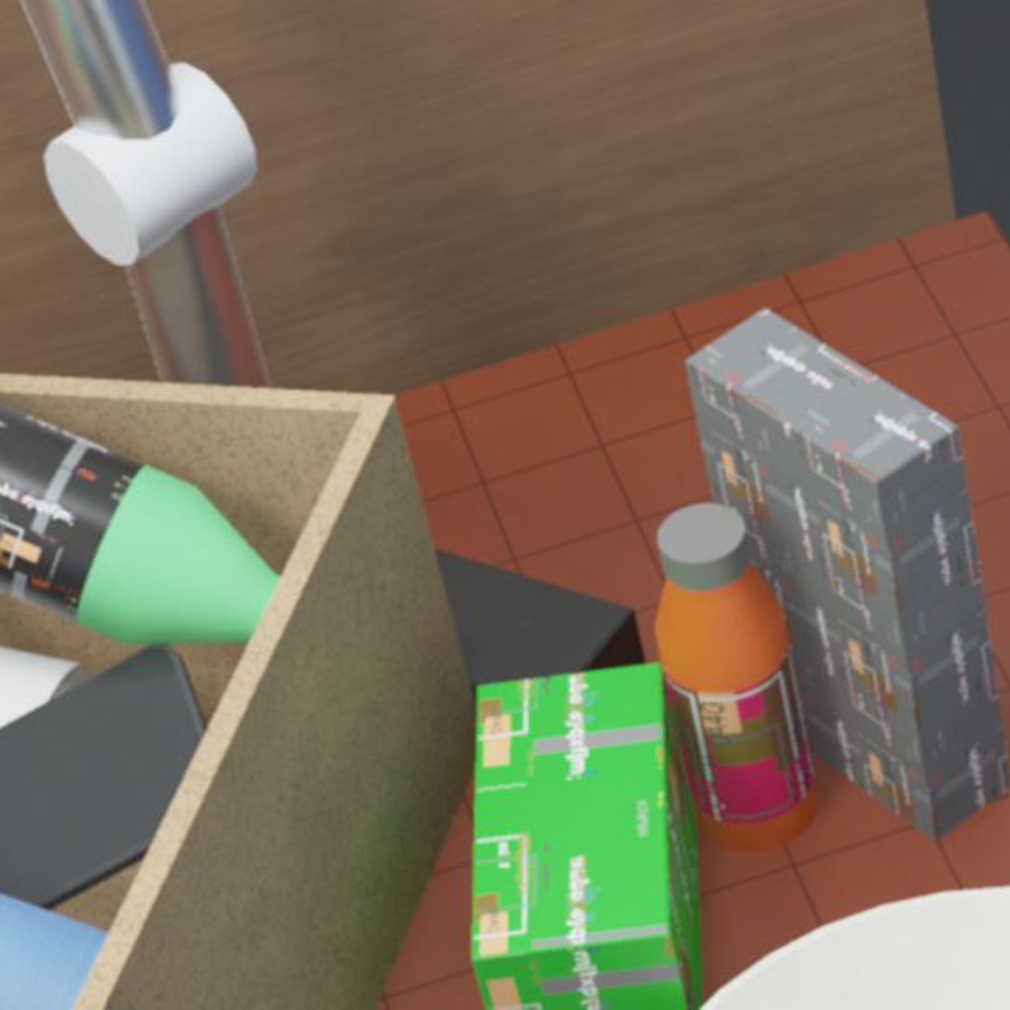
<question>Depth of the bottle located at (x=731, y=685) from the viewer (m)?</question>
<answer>about 1.34 m</answer>
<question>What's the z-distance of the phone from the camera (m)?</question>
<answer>about 1.34 m</answer>
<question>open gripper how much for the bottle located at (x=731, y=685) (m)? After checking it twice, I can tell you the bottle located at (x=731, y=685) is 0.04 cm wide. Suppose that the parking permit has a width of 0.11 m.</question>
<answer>I think there's been a mix-up: it looks like 0.04 m, not 0.04 cm.</answer>
